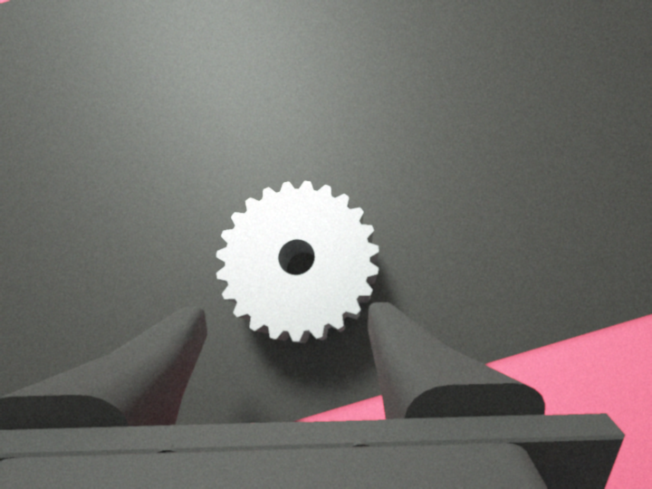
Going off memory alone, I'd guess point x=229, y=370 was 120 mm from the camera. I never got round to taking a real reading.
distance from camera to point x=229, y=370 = 151 mm
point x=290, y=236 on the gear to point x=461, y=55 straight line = 118 mm
